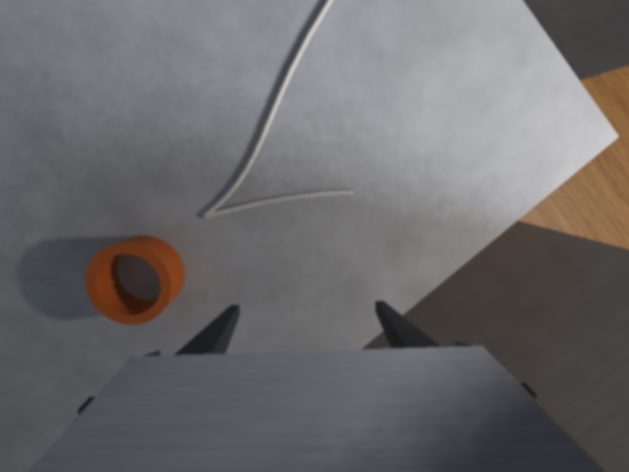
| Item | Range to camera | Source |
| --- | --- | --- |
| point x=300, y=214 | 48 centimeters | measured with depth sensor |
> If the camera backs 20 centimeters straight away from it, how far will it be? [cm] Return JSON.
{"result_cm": 68}
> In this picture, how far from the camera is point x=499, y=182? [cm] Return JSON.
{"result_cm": 47.9}
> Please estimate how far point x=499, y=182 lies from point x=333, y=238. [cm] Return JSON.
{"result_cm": 23.9}
